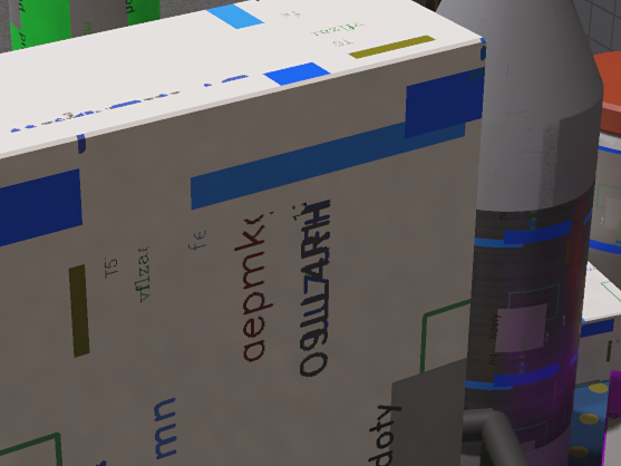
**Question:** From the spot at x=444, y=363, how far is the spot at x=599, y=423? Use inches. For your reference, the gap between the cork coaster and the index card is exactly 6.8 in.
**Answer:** 13.7 in

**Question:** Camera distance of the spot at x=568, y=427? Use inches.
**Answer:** 29 in

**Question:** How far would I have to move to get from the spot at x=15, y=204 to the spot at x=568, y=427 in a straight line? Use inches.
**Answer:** 15.8 in

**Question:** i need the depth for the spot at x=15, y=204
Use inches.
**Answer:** 15.1 in

